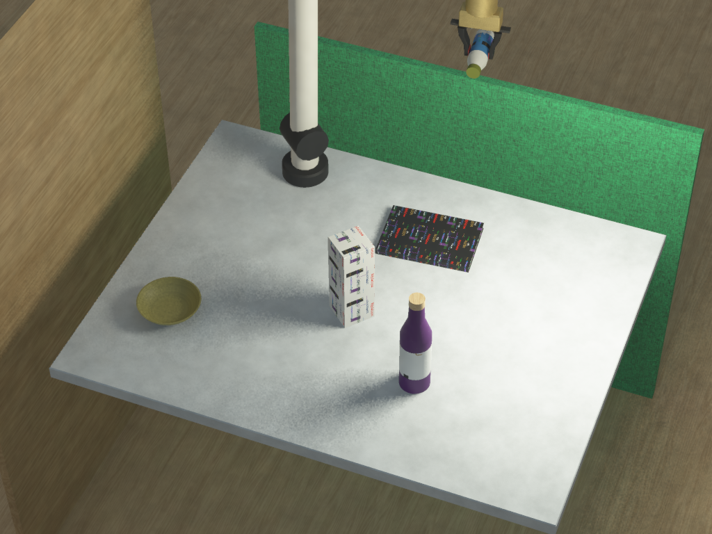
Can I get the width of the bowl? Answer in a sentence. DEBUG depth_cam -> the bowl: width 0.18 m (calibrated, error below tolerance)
Width-wise, the bowl comes in at 0.18 m.
